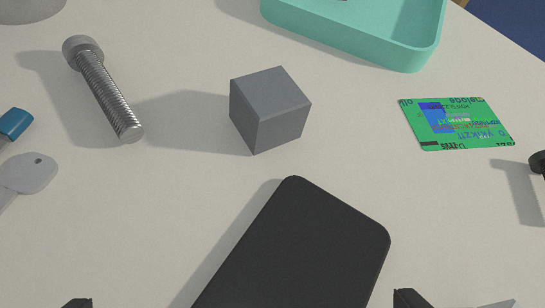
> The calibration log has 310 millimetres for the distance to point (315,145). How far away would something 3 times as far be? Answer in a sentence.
That would be 930 millimetres.
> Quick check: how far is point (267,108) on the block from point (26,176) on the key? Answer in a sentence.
A string stretched from point (267,108) on the block to point (26,176) on the key would measure 198 millimetres.
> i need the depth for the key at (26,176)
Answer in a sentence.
The camera sees the key at (26,176) at a depth of 247 millimetres.
